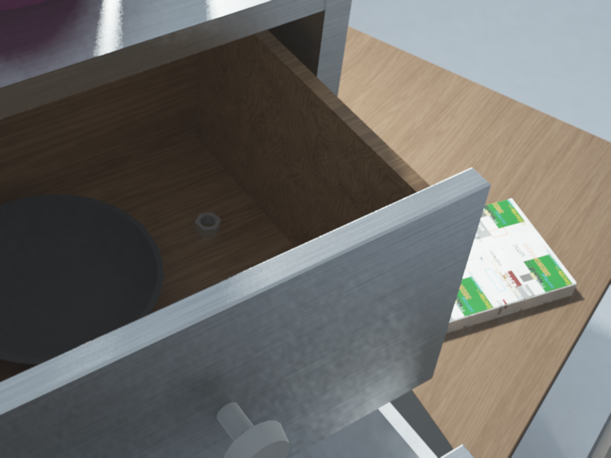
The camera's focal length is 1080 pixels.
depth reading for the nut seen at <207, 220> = 60.2 cm
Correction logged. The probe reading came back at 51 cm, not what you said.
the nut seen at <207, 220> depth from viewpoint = 51 cm
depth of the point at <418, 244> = 37.6 cm
